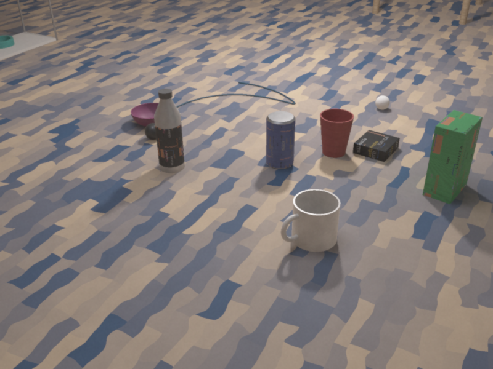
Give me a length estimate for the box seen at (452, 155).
About 189 millimetres.
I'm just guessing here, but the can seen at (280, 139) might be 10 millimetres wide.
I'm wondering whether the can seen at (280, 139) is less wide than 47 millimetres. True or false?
False.
